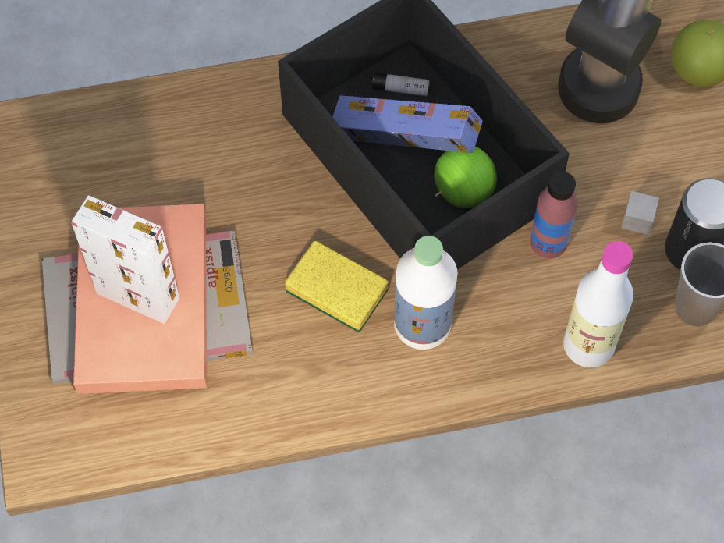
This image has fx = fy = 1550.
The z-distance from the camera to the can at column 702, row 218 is 5.7 ft.
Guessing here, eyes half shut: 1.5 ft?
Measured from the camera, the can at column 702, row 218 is 5.7 ft away.
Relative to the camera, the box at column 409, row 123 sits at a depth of 6 ft.
